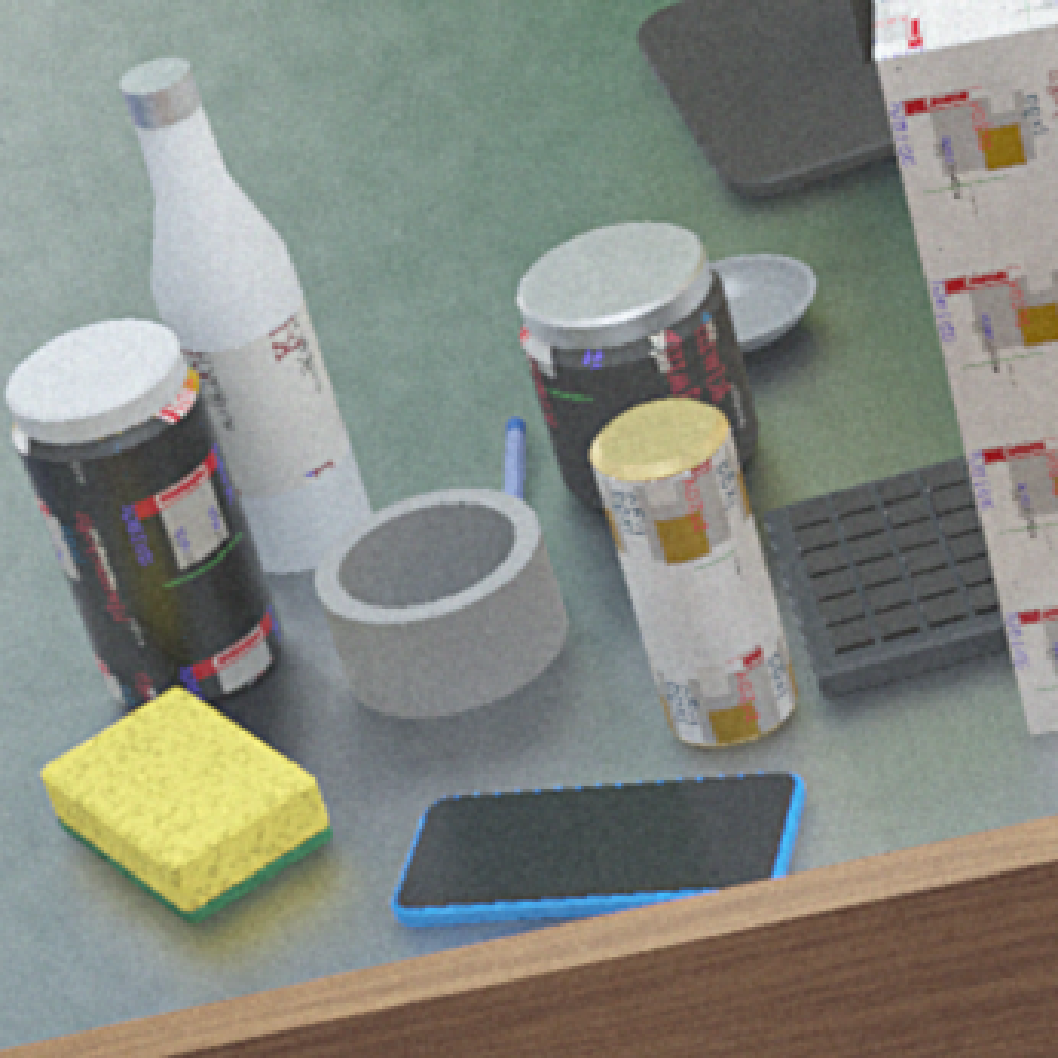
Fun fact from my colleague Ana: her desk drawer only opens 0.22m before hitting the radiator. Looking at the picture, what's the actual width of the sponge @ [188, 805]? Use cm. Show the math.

Depth ≈ 171.4 cm
Endpoints: (103, 857), (271, 751)
Span in pixels = √((271 - 103)² + (857 - 751)²) = 199 px
Focal length ≈ 4290 px
Physical span = depth · span in pixels / focal length = 171.4 · 199 / 4290 = 8.0 cm
